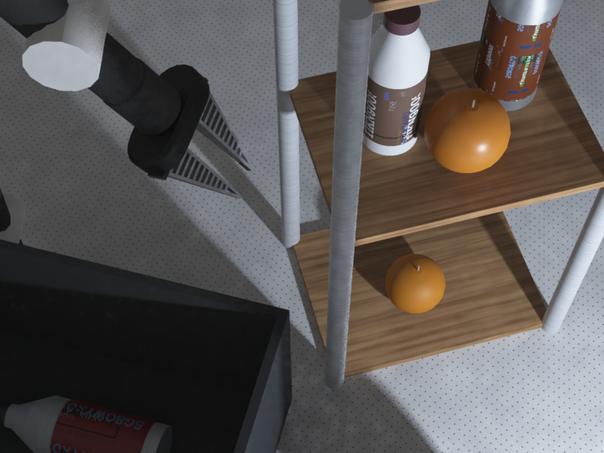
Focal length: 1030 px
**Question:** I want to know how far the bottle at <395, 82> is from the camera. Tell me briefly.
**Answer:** 87.3 cm.

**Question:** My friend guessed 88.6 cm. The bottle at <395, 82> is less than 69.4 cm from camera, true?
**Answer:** no

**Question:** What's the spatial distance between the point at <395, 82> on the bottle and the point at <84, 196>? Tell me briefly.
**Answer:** ~56.9 cm

